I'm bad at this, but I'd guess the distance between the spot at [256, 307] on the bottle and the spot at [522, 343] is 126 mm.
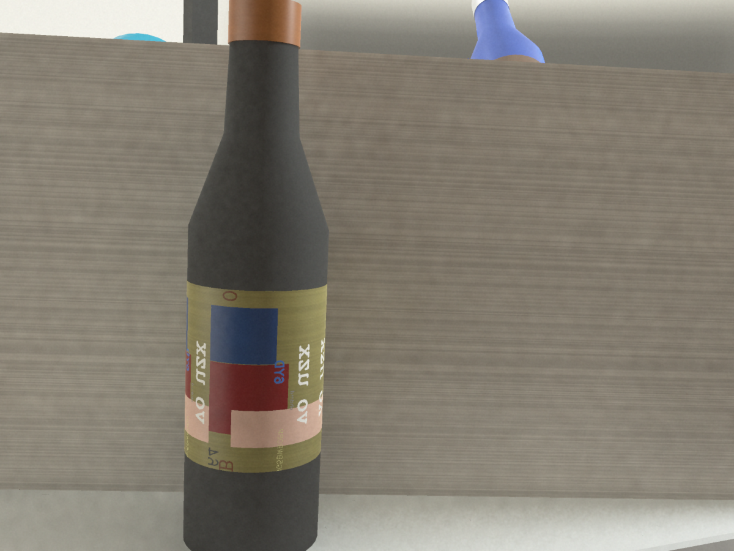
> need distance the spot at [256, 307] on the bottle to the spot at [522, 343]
152 mm
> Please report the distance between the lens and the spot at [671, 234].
402 mm
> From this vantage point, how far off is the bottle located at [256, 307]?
317 mm
